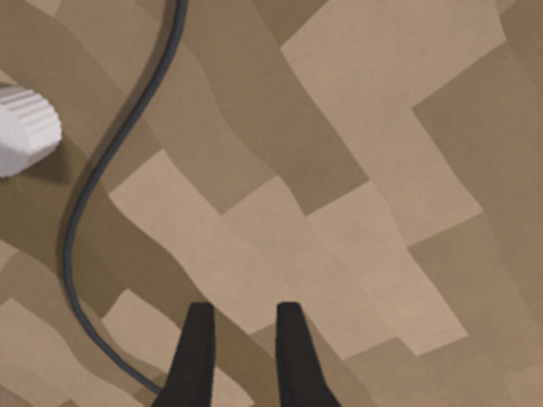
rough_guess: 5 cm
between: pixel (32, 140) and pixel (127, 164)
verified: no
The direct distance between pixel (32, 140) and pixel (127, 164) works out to 4 cm.
